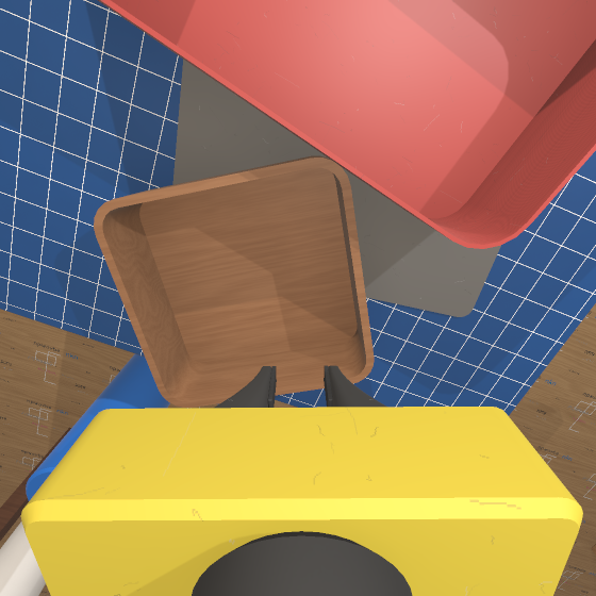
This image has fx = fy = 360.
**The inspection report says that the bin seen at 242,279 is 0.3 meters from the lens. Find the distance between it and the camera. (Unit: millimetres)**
300 mm from the camera.

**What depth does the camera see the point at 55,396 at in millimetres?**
It's 1515 mm away.

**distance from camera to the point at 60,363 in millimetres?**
That's 1452 mm.

